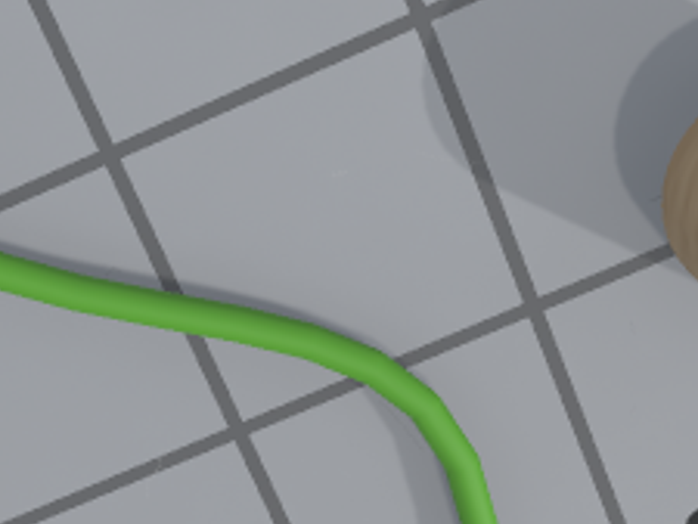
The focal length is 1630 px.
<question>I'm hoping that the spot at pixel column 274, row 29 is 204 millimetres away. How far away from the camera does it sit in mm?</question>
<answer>269 millimetres</answer>
